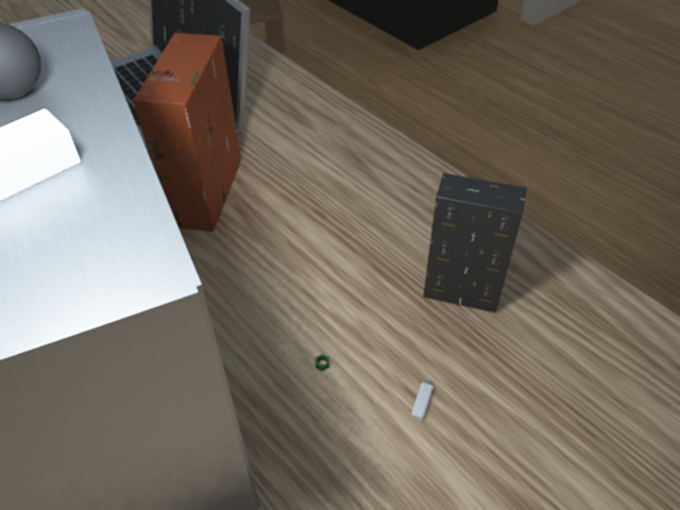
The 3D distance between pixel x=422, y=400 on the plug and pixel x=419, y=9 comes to 224.7 cm.
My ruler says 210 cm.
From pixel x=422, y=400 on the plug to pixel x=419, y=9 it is 210 cm.
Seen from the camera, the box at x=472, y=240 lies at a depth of 67.5 cm.
